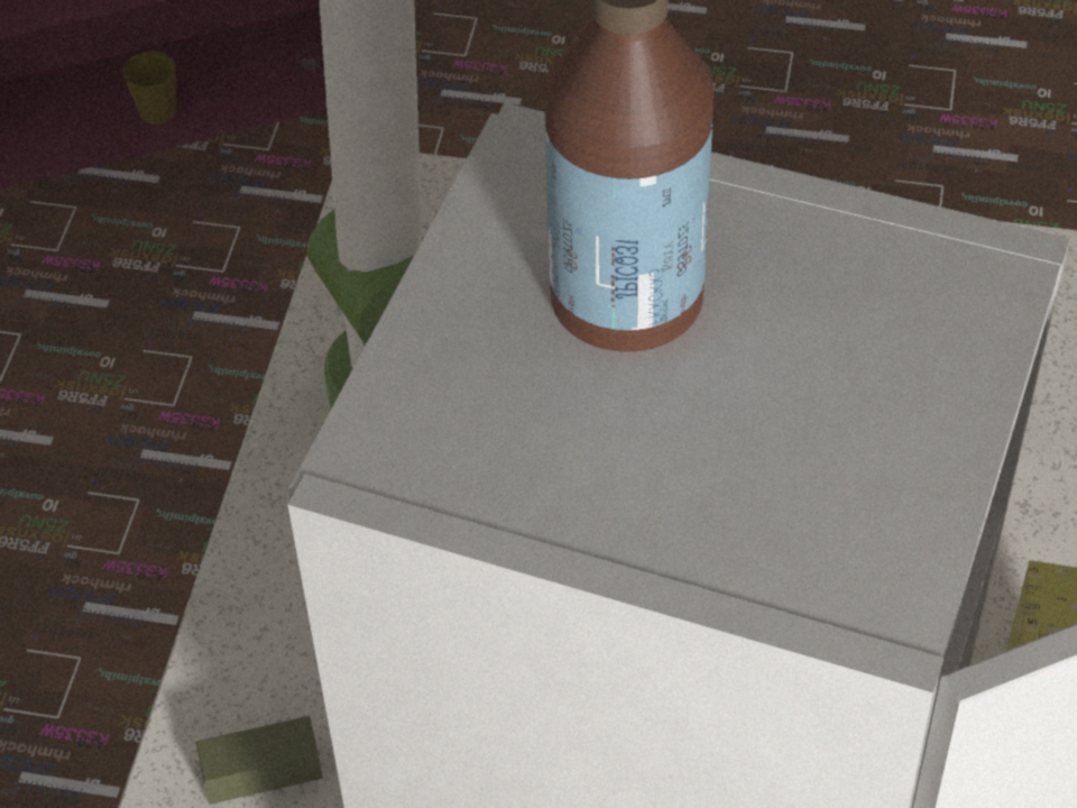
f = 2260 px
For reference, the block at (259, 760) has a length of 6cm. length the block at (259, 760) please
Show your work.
Real span ≈ 6.0 cm (as stated)
No estimate is needed, so the answer is 6.0 cm.
